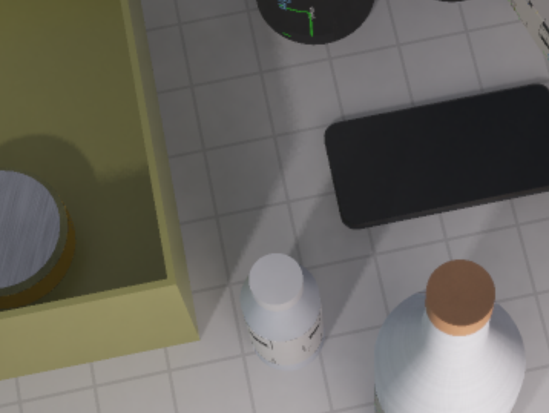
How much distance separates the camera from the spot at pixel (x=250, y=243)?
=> 998 mm
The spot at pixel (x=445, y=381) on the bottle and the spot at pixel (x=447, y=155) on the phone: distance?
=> 295 mm
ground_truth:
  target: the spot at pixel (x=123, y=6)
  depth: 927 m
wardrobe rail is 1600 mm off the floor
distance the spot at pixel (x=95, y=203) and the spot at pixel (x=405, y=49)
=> 229 mm
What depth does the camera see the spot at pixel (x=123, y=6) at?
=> About 927 mm, going by the photo. Is 927 m a typo?
